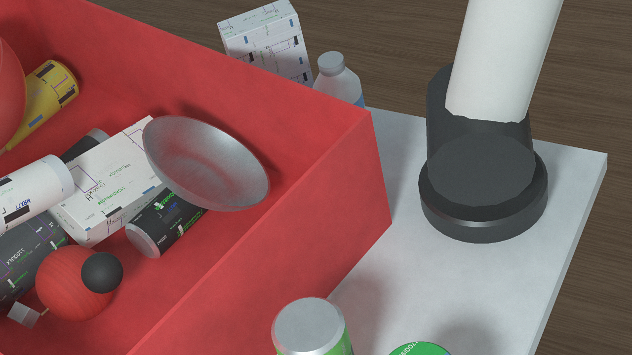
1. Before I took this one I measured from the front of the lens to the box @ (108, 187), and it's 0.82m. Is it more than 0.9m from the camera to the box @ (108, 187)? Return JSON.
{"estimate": false}
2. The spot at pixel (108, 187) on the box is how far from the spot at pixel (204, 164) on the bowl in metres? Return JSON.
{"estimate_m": 0.086}
